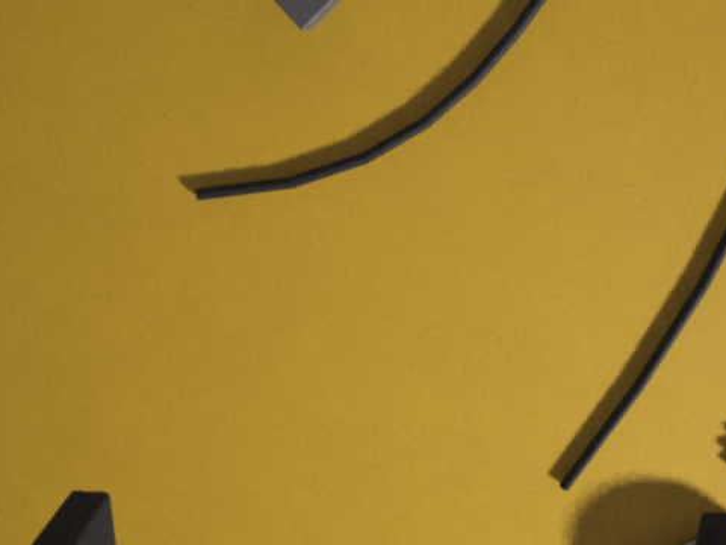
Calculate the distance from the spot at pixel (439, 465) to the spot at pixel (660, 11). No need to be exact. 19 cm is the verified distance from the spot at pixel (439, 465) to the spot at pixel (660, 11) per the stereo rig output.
19 cm
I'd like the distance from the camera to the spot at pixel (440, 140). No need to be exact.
25 cm
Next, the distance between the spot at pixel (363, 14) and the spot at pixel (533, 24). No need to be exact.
6 cm
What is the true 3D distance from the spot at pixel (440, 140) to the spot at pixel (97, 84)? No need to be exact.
12 cm
